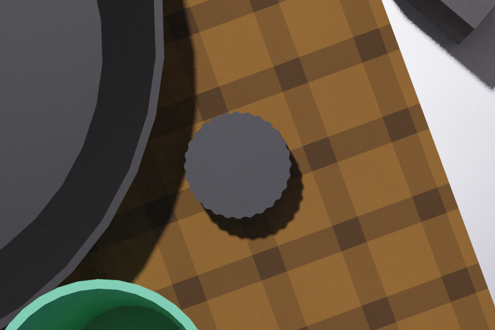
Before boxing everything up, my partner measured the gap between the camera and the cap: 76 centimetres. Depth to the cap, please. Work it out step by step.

Distance from the camera ≈ 76.0 cm (given)
So the depth is 76.0 cm.
